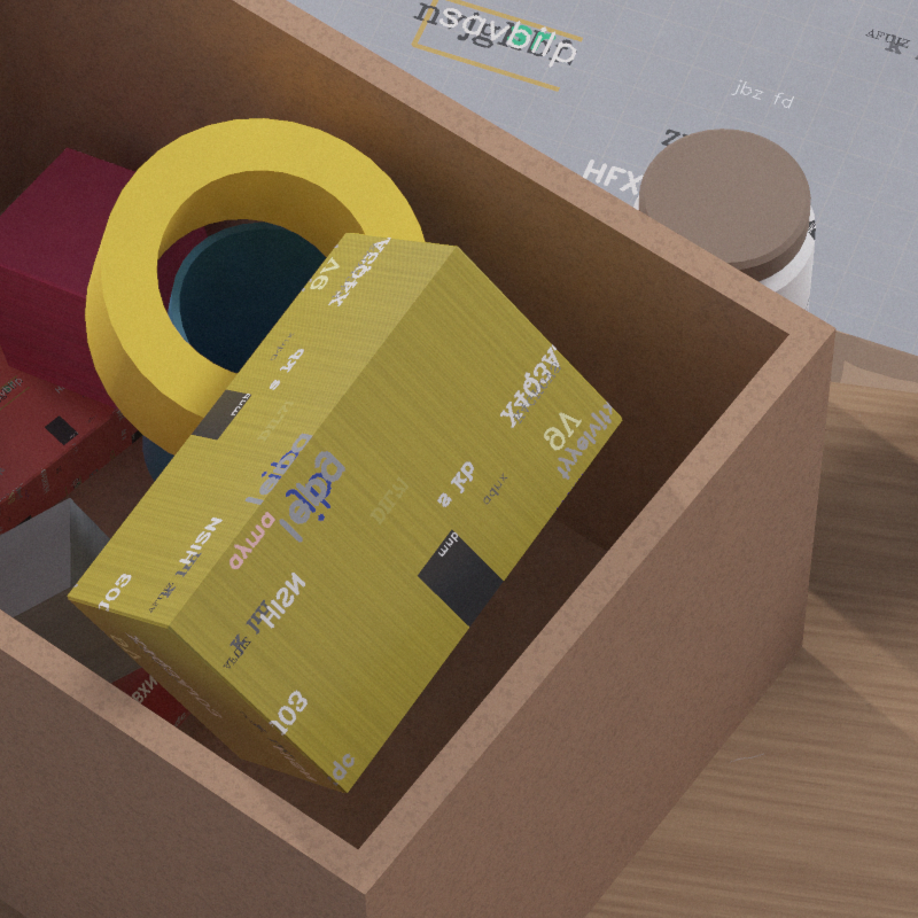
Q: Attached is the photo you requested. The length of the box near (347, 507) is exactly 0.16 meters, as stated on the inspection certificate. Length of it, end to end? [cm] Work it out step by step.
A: Physical size ≈ 16.0 cm (your figure)
So the length is 16.0 cm.
